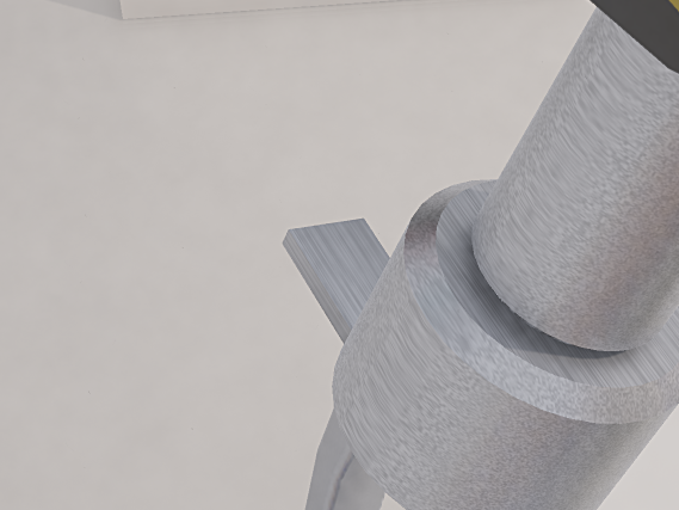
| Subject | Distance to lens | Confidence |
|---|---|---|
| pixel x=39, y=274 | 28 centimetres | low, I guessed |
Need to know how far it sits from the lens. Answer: 176 centimetres
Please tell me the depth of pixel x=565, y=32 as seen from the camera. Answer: 193.2 centimetres
